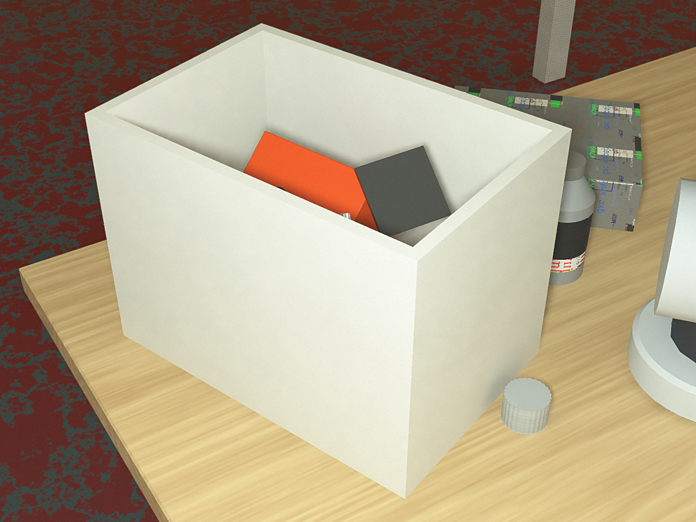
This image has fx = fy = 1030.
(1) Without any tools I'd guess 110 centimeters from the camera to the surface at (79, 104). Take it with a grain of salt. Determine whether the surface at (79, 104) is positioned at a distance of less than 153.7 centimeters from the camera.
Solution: Nope
